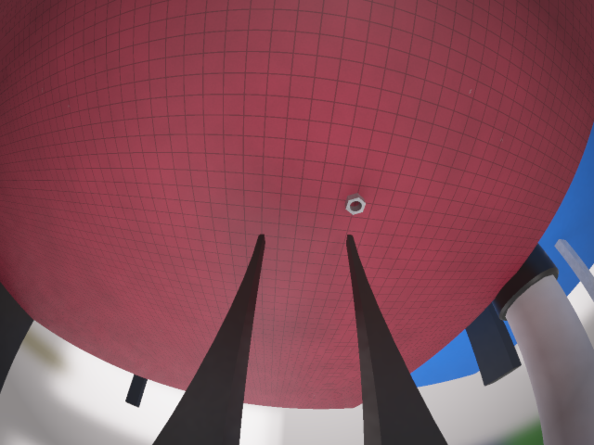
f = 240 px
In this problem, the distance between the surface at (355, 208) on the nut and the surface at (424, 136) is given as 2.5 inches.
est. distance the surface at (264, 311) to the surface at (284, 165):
6.2 inches.
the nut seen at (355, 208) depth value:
5.9 inches.
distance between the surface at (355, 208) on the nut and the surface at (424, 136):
2.5 inches.
